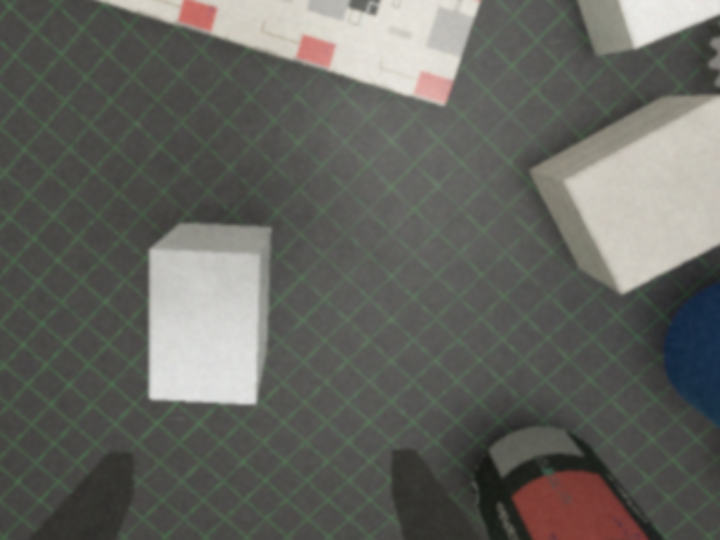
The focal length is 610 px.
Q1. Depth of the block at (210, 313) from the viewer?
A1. 24 cm.

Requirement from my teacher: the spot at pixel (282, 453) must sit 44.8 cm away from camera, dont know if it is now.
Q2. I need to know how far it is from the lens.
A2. 32 cm.

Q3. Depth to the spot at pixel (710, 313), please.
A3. 29.5 cm.

